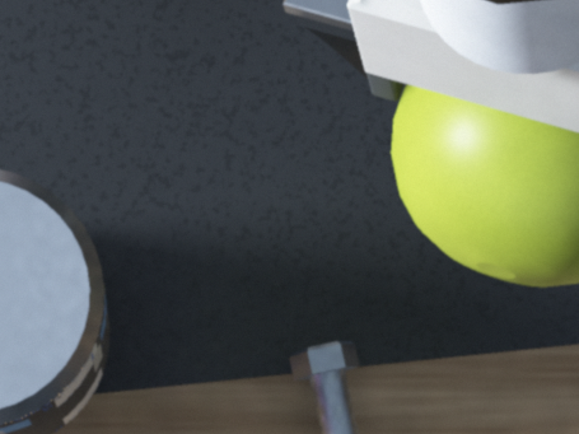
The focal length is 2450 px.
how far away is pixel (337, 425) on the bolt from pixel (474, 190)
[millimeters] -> 207 mm
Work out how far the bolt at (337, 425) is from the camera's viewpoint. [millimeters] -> 782 mm
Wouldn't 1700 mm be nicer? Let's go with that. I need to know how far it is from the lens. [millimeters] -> 782 mm
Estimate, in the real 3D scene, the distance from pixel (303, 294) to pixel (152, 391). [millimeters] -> 58 mm
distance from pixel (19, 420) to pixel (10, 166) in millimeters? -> 136 mm
